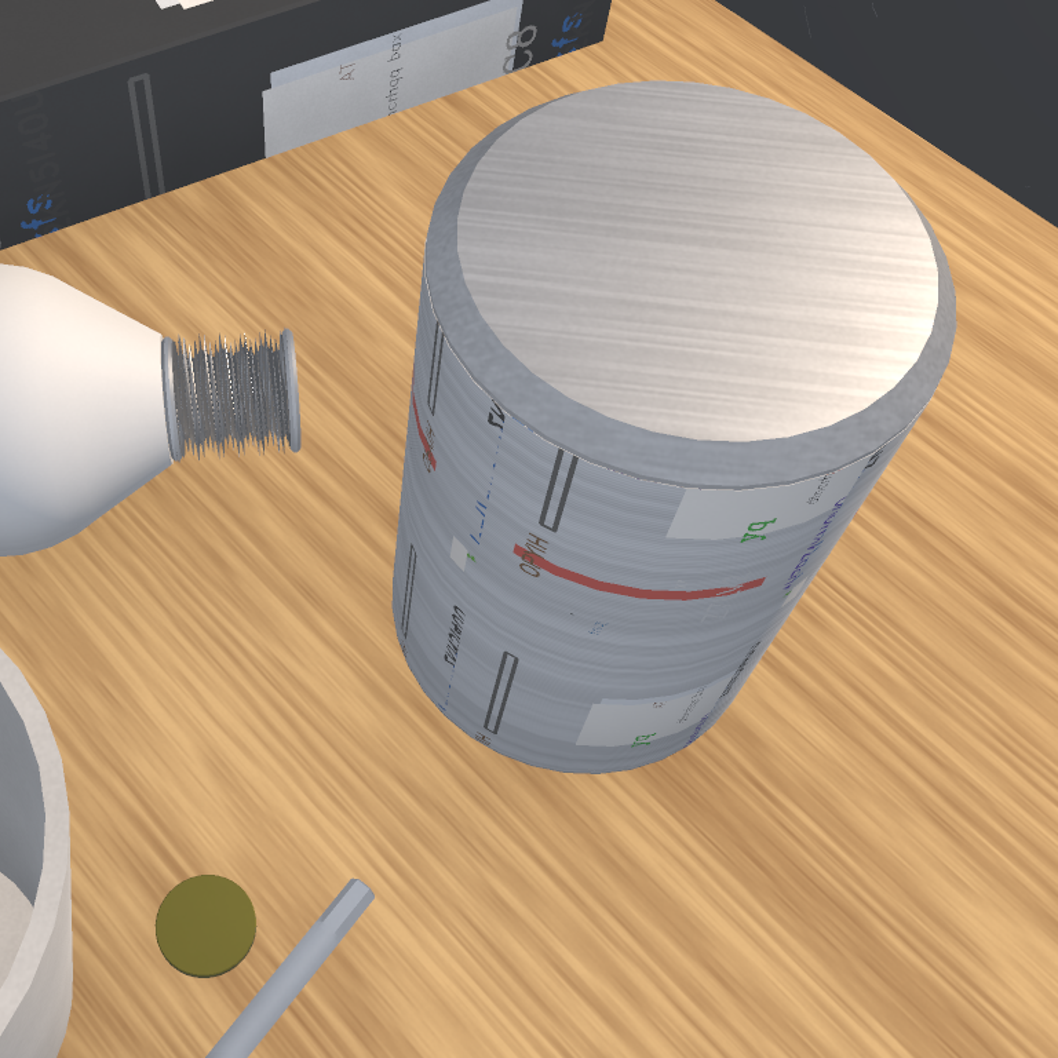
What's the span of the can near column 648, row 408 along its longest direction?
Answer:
12.3 centimetres
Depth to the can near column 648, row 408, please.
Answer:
17 centimetres
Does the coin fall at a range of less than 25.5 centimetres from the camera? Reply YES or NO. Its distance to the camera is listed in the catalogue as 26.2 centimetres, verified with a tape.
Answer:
NO
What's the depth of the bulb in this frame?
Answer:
26.2 centimetres
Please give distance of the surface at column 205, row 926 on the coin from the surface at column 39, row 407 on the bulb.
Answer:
10.7 centimetres
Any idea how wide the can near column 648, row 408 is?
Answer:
7.9 centimetres
